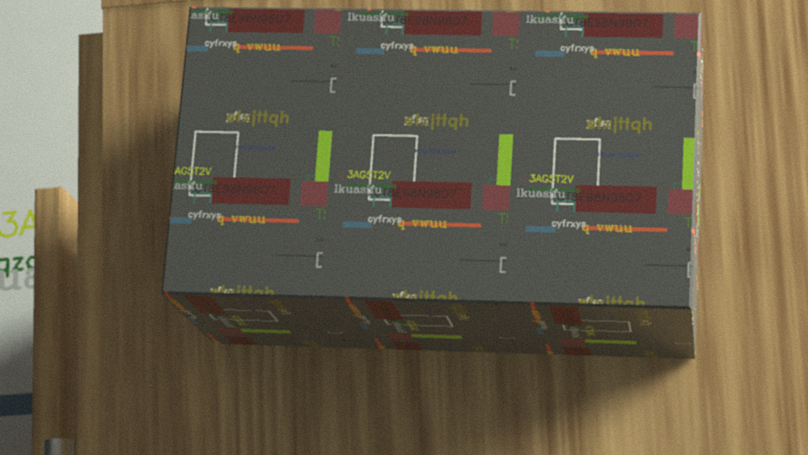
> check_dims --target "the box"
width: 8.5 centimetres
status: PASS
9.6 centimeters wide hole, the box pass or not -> Yes.
